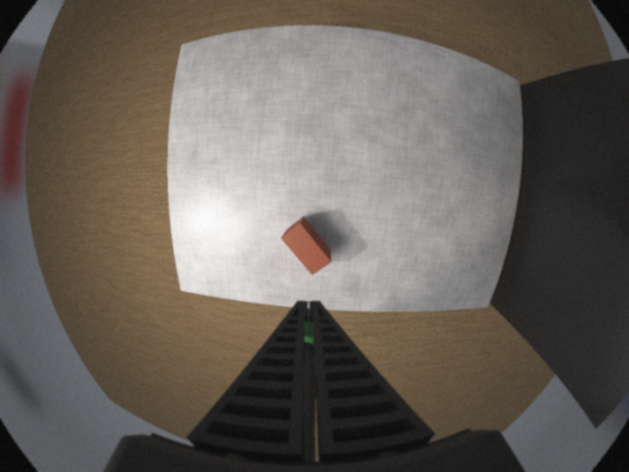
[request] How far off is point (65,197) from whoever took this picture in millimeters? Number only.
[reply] 1280
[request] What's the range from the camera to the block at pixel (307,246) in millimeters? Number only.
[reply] 360
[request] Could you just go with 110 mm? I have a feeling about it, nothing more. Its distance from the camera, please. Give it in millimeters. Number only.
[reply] 360
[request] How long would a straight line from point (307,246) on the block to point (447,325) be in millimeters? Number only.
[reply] 1617
